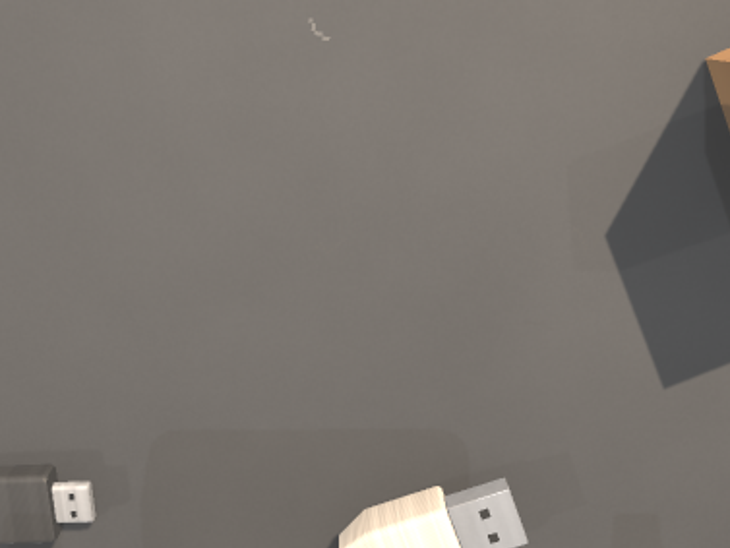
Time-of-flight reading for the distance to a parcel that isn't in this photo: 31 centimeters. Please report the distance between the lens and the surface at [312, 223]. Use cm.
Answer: 15.6
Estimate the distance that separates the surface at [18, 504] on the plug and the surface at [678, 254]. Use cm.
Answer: 12.8
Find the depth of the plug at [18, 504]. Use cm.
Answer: 16.4
